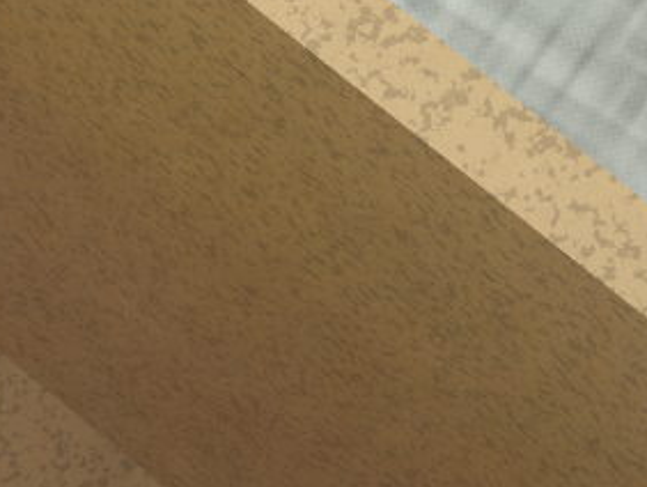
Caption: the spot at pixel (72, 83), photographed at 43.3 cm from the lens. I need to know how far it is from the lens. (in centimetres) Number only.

43.3

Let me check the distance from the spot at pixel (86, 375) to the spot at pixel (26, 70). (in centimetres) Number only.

11.6

